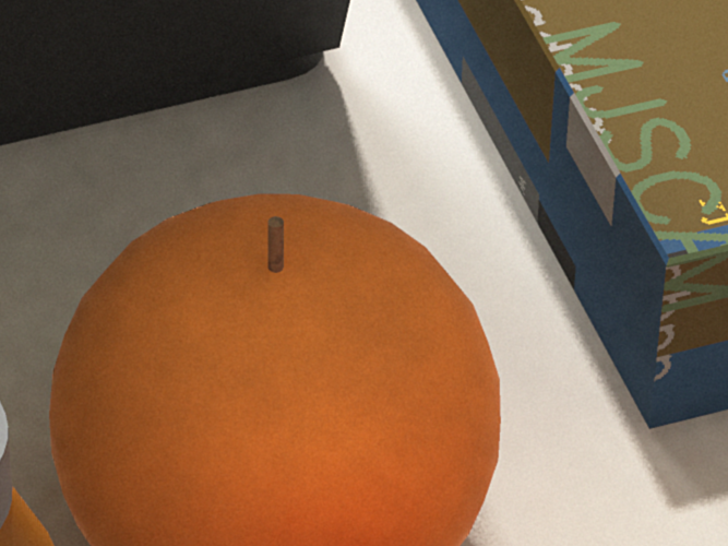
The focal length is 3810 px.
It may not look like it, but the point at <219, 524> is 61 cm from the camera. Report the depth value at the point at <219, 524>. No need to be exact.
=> 61 cm.
